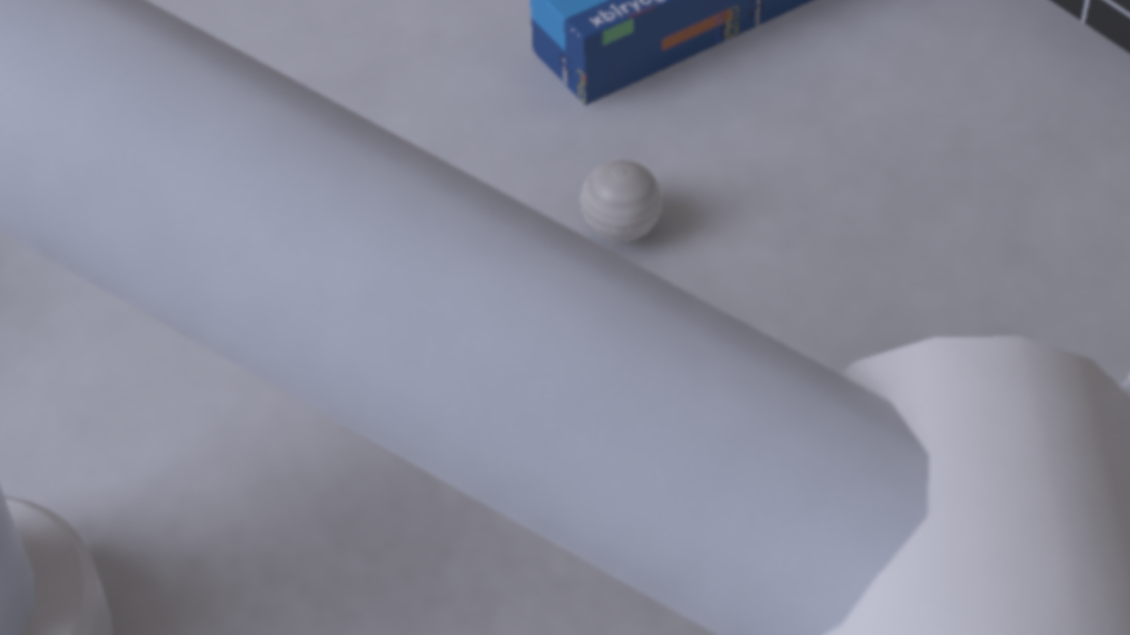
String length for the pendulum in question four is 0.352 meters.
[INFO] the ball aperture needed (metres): 0.032
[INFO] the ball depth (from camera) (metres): 0.792
